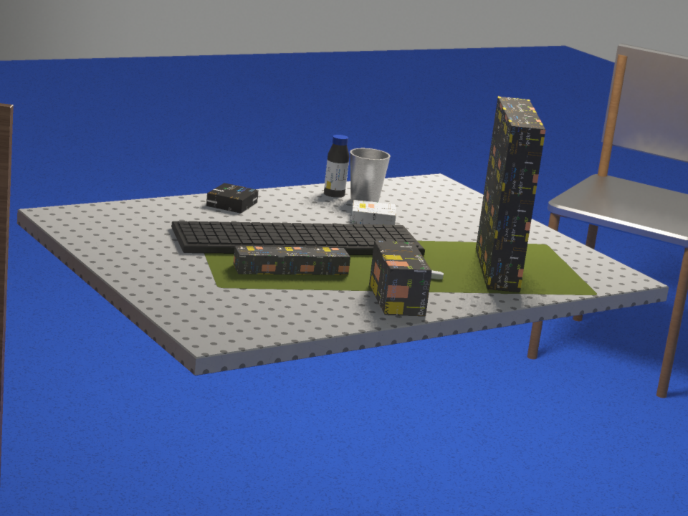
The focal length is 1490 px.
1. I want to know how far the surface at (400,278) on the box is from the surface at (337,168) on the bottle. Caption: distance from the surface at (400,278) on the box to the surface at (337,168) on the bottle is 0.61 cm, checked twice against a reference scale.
It looks closer to 0.61 metres, so I'd double-check that 0.61 cm.
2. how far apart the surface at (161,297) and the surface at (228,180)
I get 3.2 metres.
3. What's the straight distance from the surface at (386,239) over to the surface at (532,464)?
roughly 1.13 metres
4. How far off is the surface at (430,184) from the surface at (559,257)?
About 0.44 metres.
